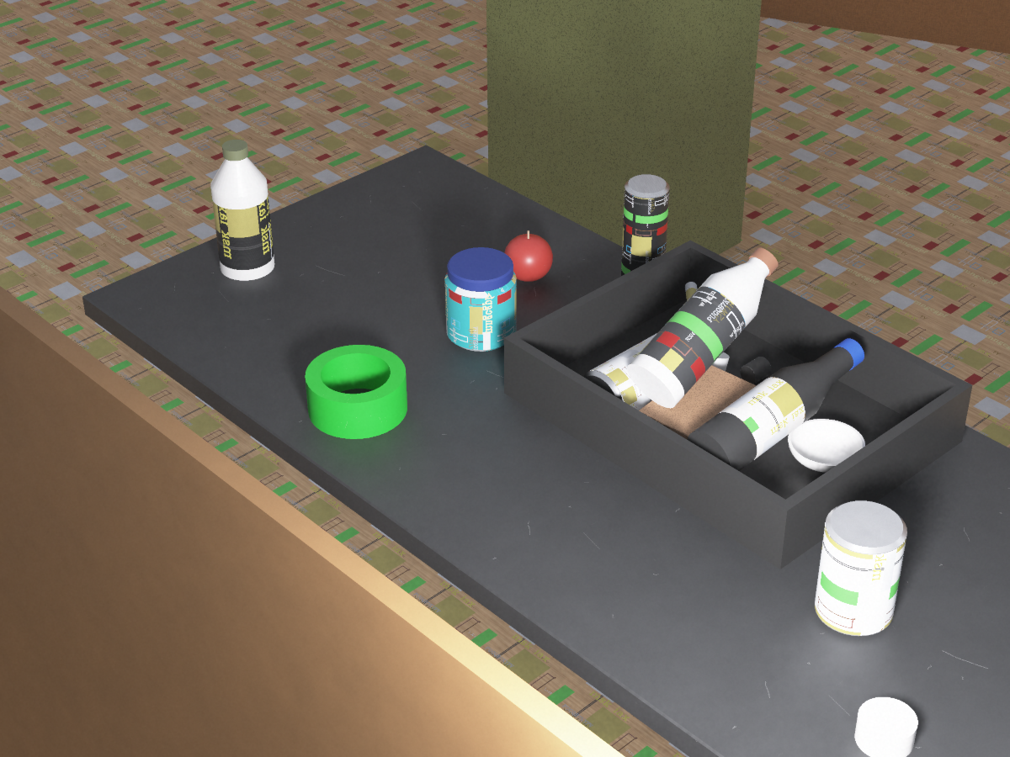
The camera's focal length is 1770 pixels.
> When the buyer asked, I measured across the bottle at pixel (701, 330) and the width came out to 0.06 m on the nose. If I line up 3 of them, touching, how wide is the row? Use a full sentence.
Going by the figure you gave, it's 0.18 m.
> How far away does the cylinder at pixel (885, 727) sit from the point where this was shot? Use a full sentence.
The camera sees the cylinder at pixel (885, 727) at a depth of 1.44 m.
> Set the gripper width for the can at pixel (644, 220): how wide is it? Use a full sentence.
The width across the can at pixel (644, 220) works out to 0.05 m.
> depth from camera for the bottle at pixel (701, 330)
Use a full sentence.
The distance from the camera to the bottle at pixel (701, 330) is 1.74 m.
